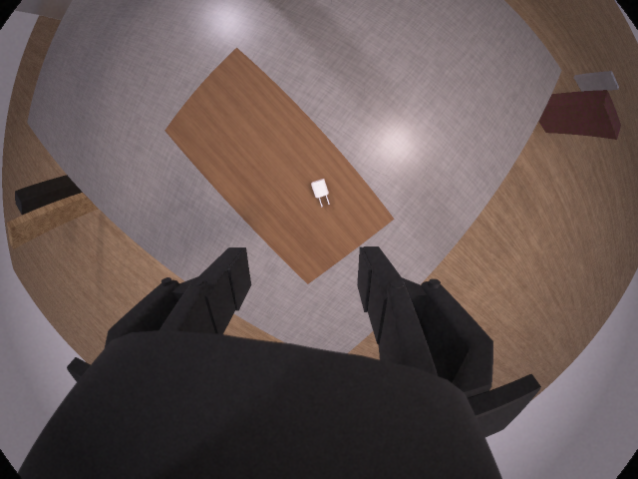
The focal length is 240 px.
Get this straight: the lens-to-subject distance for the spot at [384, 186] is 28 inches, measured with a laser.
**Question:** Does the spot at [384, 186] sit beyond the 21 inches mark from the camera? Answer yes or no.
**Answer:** yes

